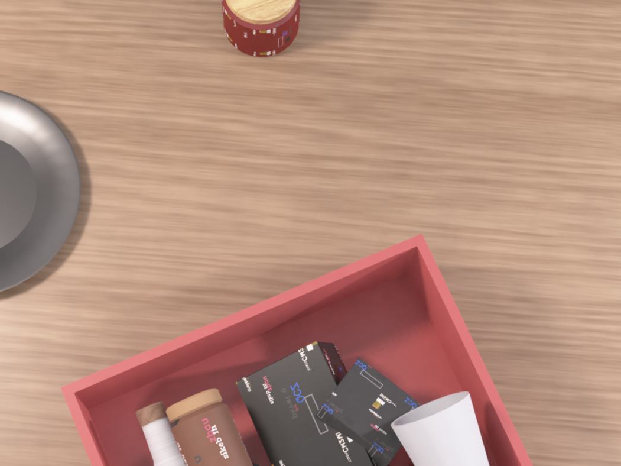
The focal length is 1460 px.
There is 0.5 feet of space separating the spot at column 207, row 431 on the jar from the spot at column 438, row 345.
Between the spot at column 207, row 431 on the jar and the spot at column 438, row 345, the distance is 0.5 feet.
